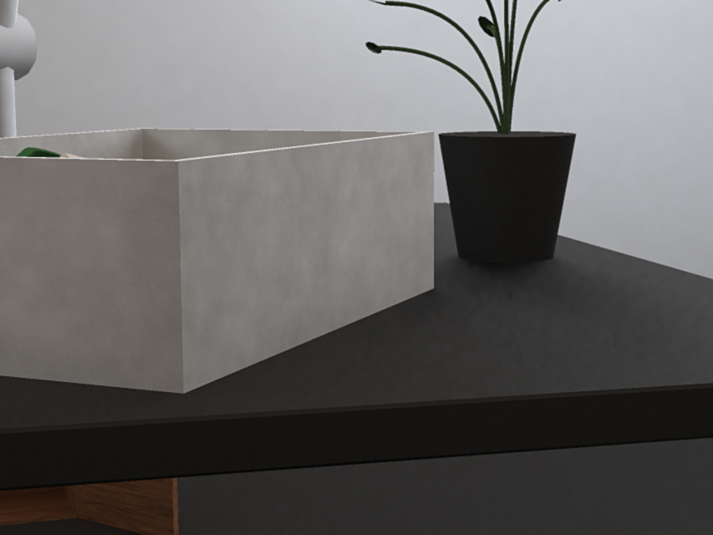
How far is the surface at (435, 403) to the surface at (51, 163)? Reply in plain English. Straight line: 9.4 inches.
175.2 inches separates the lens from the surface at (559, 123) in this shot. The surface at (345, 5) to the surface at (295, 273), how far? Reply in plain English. I get 135.9 inches.
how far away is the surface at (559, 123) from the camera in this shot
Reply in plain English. That's given as 175.2 inches.
